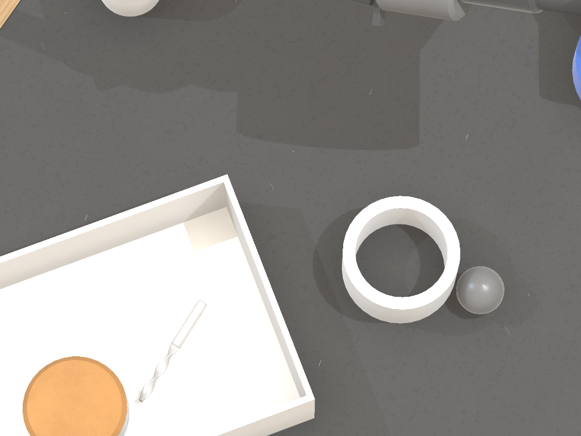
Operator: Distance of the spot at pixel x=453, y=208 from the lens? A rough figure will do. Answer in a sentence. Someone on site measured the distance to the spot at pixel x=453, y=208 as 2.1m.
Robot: The spot at pixel x=453, y=208 has a depth from the camera of 2.1m.
